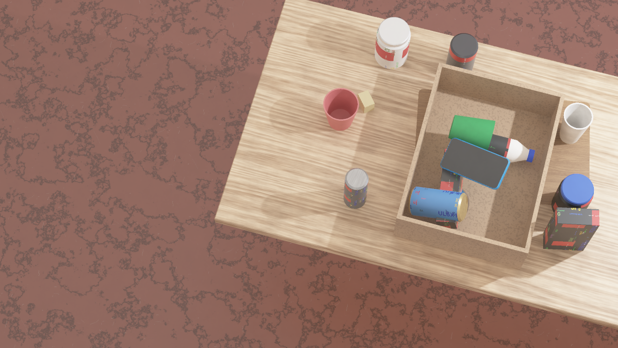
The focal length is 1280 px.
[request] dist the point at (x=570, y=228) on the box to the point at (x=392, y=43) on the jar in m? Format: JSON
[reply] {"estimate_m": 0.6}
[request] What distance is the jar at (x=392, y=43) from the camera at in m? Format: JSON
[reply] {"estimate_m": 2.99}
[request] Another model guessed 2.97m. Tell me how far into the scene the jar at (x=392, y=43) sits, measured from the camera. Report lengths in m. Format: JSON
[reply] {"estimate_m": 2.99}
